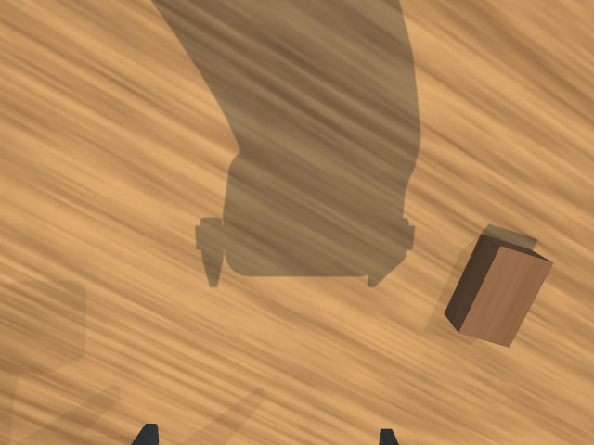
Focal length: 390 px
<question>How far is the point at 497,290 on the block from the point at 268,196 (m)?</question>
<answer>~0.118 m.</answer>
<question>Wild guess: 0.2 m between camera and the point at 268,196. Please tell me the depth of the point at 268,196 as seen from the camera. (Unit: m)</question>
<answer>~0.193 m.</answer>
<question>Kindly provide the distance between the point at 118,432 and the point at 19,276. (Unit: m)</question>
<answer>~0.105 m.</answer>
